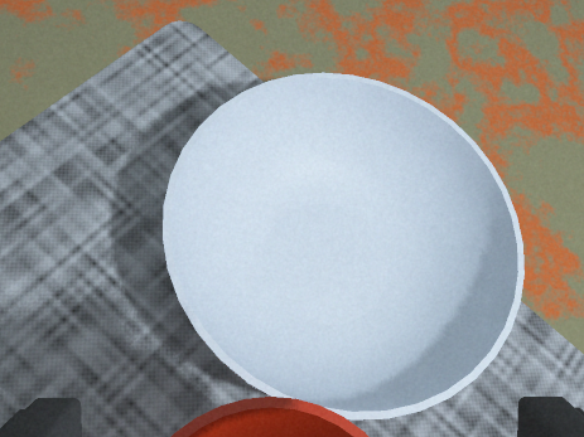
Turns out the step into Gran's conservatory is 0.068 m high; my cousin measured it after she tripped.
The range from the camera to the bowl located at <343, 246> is 0.319 m.
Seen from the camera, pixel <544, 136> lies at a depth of 0.377 m.
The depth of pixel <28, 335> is 0.278 m.
